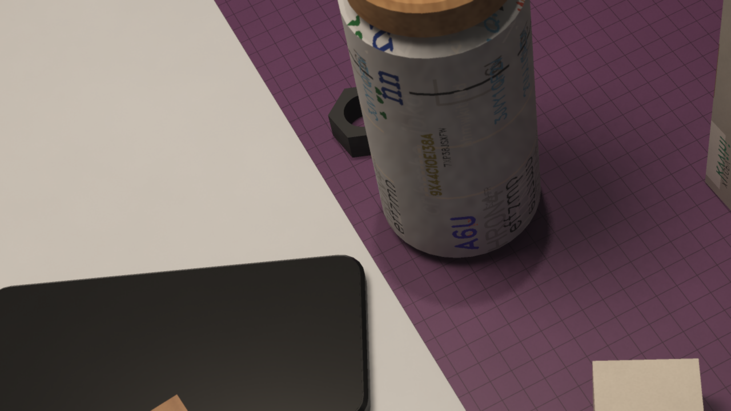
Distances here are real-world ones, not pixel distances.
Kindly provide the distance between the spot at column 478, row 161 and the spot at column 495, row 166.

Estimated: 0.4 inches.

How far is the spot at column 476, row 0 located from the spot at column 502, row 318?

Around 5.6 inches, point to point.

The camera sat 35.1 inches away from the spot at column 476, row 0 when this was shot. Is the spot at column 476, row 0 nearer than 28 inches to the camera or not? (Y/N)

N.

